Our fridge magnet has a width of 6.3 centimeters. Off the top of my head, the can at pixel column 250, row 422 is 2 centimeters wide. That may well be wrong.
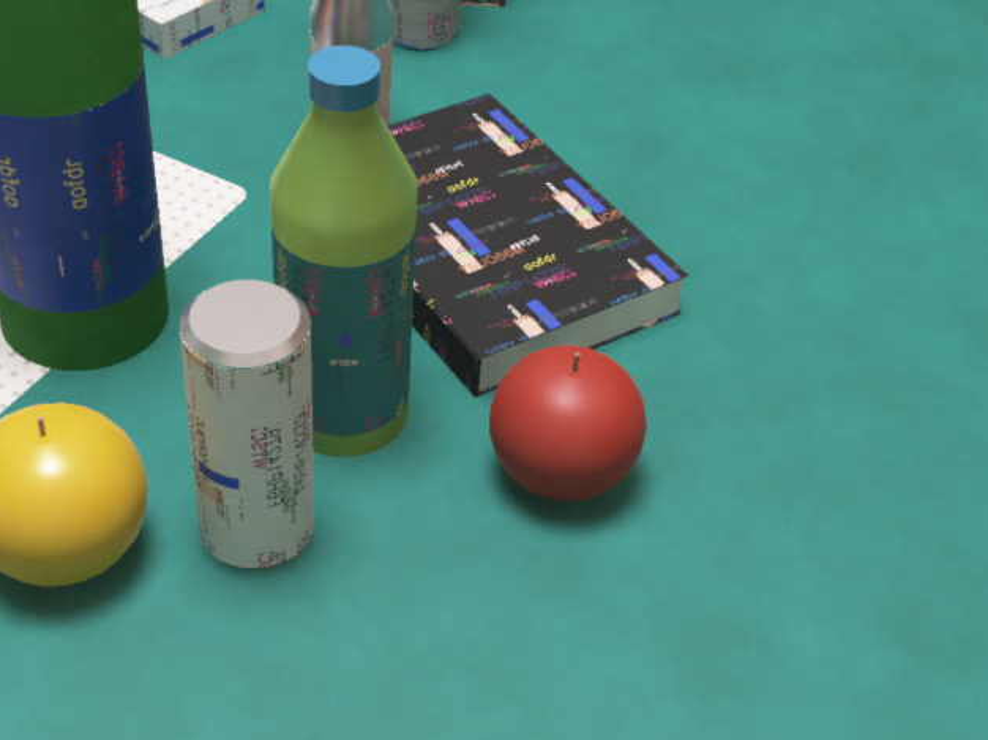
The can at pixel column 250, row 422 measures 5 centimeters across.
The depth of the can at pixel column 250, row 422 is 64 centimeters.
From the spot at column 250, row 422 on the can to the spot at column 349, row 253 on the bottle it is 9 centimeters.
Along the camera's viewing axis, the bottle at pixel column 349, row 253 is 68 centimeters out.
